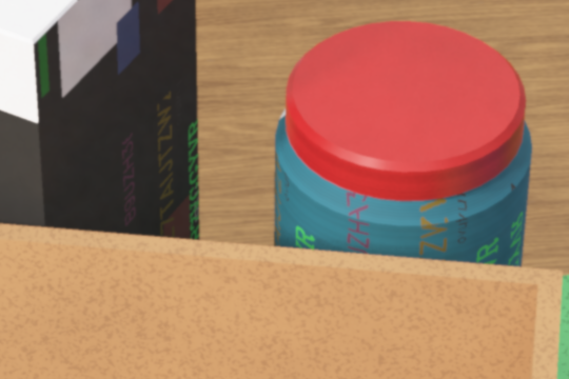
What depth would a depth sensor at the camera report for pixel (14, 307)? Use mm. 768 mm
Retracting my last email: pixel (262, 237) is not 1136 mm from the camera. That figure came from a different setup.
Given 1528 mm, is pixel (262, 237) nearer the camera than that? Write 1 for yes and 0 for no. 0
